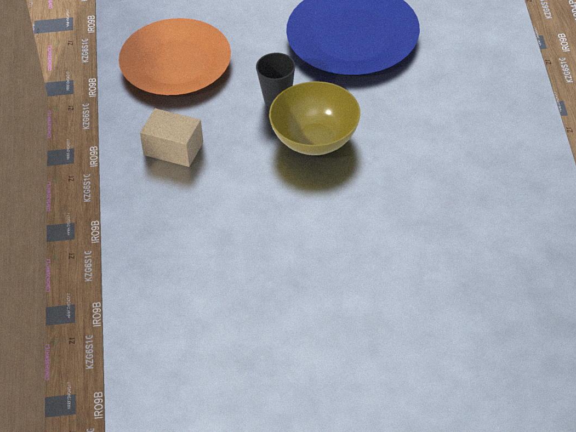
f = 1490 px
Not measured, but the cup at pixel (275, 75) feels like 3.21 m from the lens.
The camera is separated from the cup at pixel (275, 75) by 2.78 m.
